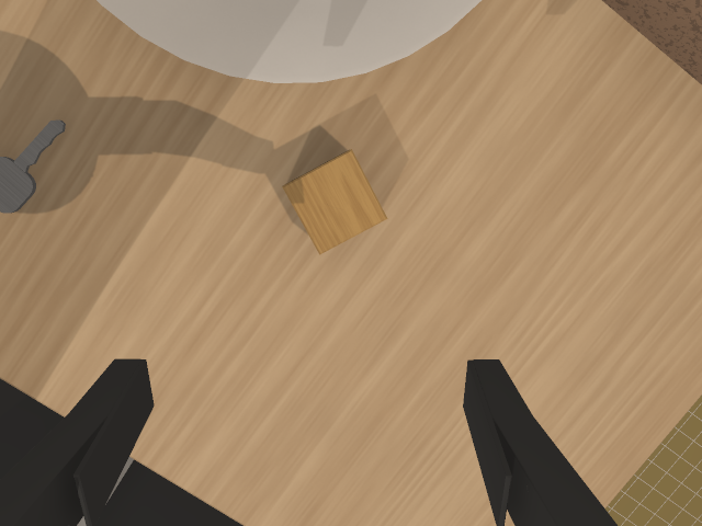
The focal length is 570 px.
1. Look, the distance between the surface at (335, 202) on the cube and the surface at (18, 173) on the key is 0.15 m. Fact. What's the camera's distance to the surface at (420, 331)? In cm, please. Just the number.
29.2
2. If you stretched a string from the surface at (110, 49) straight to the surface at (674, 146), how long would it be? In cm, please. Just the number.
27.4
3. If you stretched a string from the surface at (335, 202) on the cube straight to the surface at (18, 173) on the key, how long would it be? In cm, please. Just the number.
15
